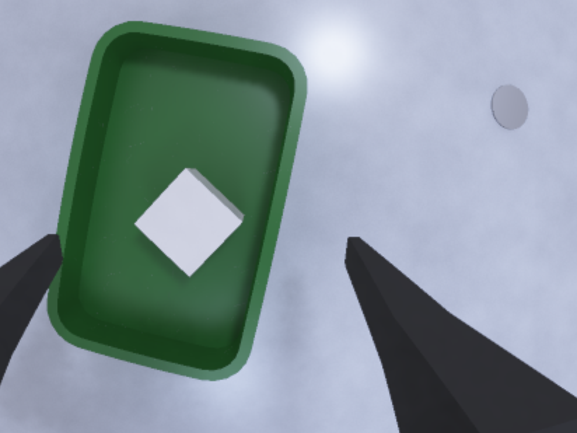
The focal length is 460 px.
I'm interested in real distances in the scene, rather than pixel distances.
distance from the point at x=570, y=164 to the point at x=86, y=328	0.293 m
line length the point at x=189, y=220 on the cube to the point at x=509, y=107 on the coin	0.187 m
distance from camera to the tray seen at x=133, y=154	0.228 m
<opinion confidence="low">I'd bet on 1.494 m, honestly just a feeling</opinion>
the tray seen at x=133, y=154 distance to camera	0.228 m
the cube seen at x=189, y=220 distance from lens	0.199 m
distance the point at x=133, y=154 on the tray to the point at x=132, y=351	0.1 m
